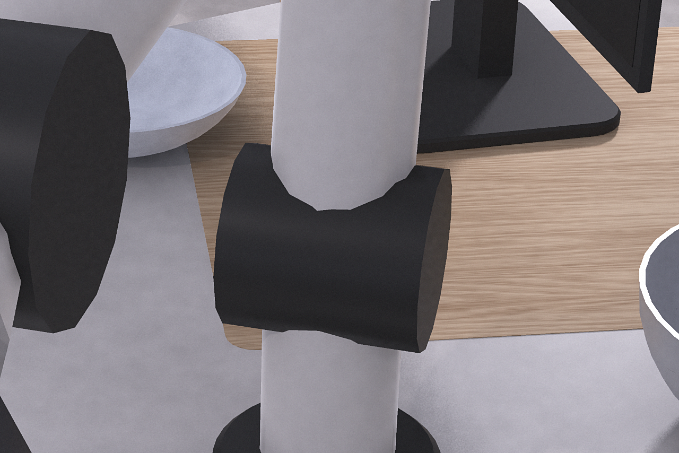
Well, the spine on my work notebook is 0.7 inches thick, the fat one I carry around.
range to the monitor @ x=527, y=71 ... 54 inches.
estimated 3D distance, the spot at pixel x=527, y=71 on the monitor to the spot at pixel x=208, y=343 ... 15.5 inches.
